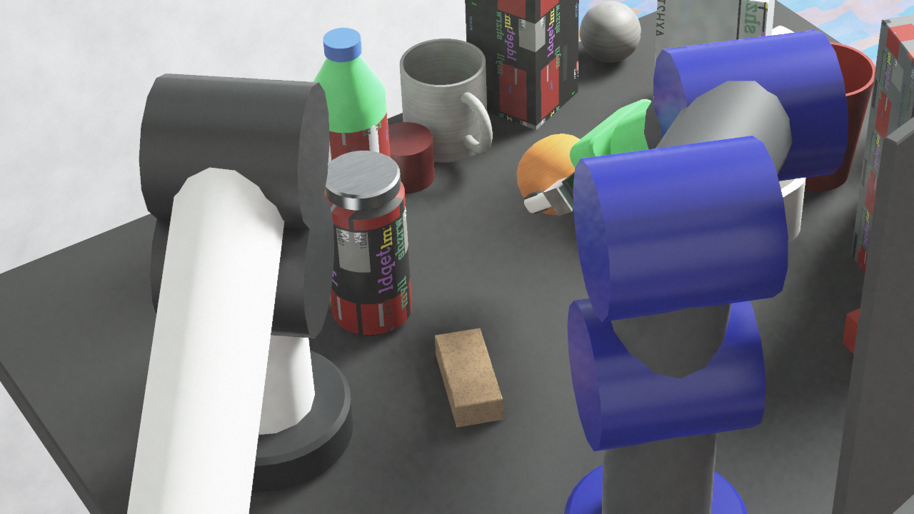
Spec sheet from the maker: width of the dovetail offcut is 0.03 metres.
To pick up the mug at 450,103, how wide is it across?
0.07 metres
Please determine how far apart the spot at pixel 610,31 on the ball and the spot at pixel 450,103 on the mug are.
0.2 metres
